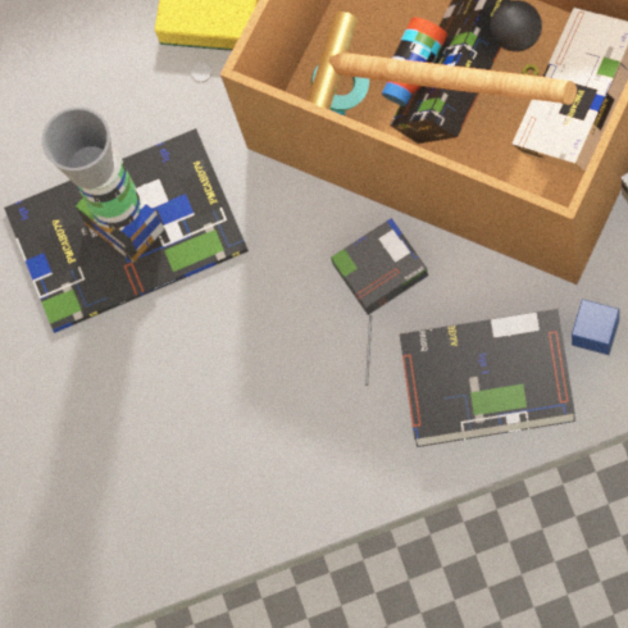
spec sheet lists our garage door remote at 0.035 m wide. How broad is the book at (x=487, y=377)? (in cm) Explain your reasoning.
Depth ≈ 303.8 cm
Edges: (407, 390), (567, 364)
Apparent span = √((567 - 407)² + (390 - 364)²) = 162 px
Focal length ≈ 2850 px
True span = depth × apparent span / focal length = 303.8 × 162 / 2850 = 17.3 cm
